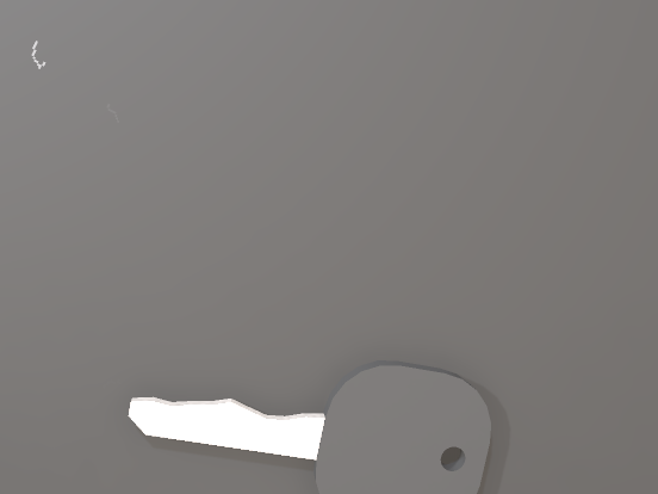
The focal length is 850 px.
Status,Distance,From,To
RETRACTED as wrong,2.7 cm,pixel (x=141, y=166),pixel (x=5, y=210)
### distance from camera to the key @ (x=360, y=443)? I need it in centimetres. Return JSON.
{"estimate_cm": 13.2}

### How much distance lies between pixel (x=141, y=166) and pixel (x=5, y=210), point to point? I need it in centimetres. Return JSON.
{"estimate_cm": 2}

